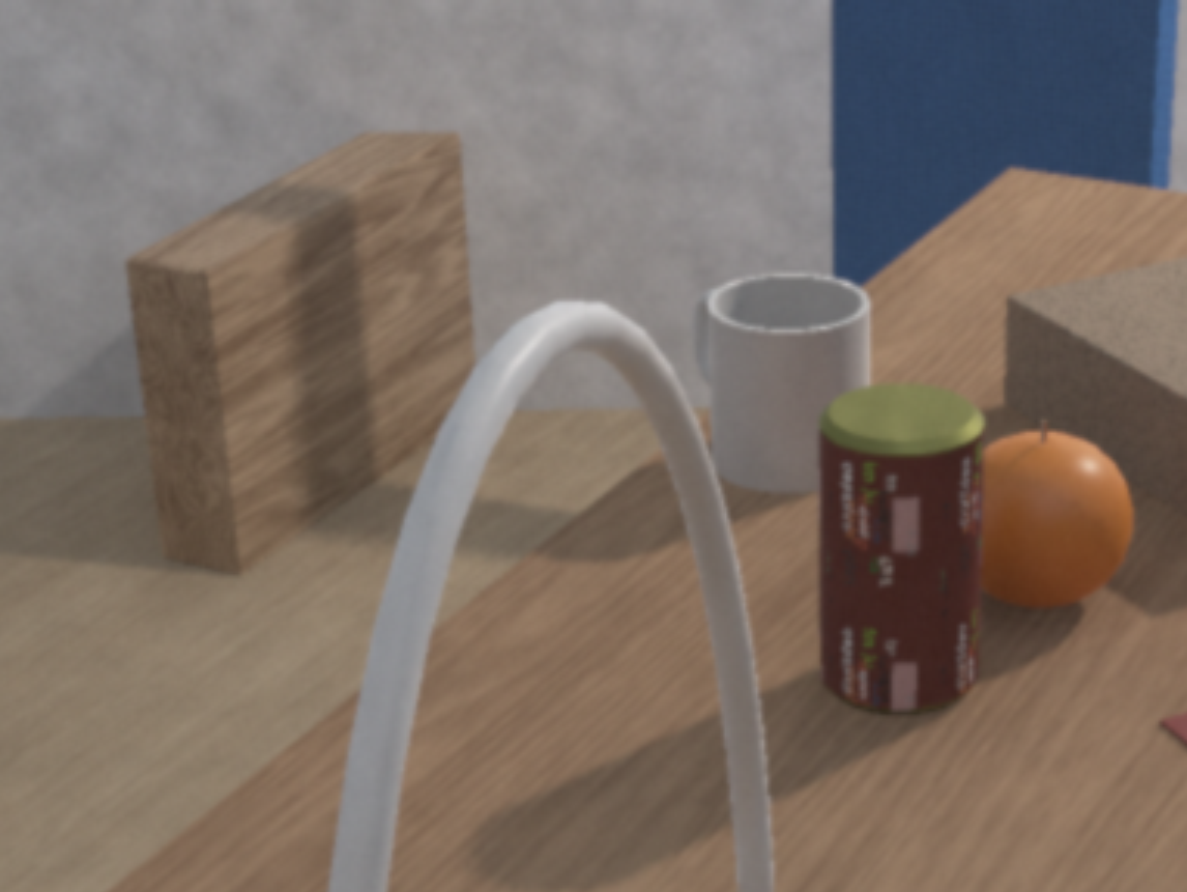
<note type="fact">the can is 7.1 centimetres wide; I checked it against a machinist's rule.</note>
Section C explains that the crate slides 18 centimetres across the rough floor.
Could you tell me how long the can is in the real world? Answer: About 14.9 centimetres
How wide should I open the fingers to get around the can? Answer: 7.1 centimetres
